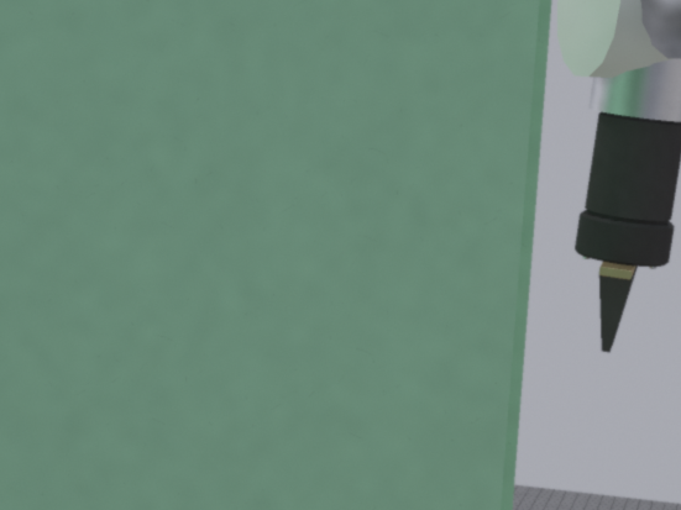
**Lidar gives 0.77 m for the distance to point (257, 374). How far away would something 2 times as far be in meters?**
1.54

